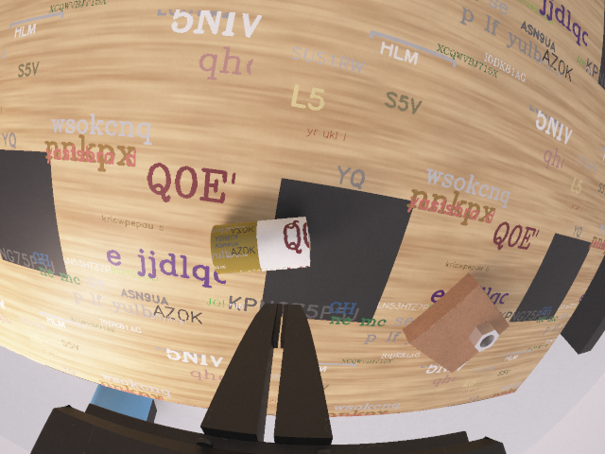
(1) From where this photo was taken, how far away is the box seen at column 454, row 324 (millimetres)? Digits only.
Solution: 242
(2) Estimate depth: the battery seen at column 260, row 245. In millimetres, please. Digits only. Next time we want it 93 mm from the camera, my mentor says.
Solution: 181
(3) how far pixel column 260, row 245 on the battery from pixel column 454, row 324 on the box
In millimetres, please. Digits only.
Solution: 191
